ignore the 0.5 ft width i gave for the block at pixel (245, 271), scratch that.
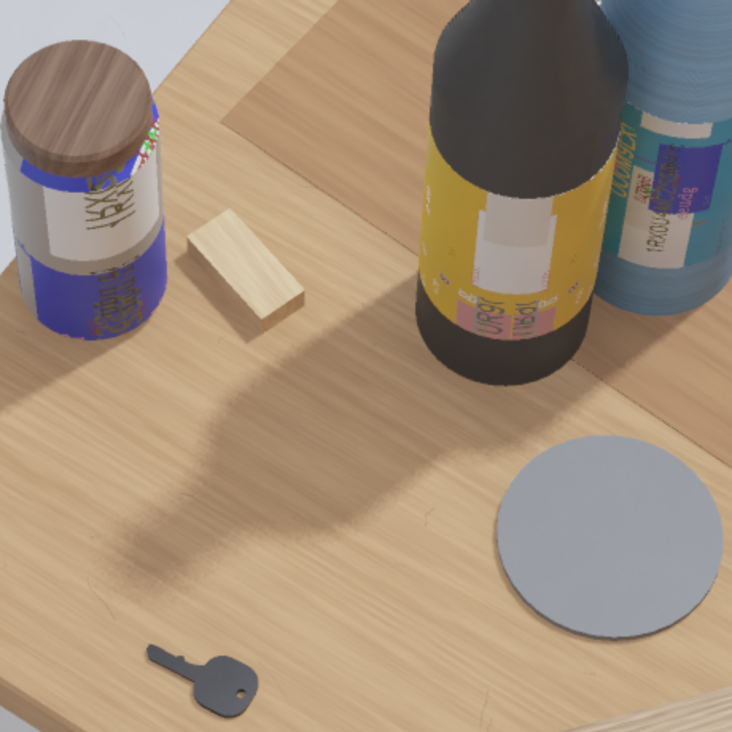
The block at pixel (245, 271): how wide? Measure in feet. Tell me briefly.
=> The block at pixel (245, 271): about 0.1 ft.
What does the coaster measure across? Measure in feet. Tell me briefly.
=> Around 0.3 ft, I'd say.
